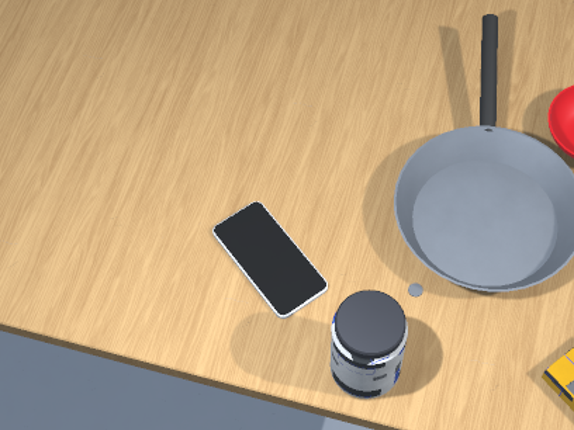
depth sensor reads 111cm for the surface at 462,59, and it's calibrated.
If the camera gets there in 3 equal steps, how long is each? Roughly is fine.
It works out to 37cm.
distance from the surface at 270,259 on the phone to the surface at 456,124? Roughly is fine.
25cm
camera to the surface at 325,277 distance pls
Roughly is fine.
Depth: 99cm.
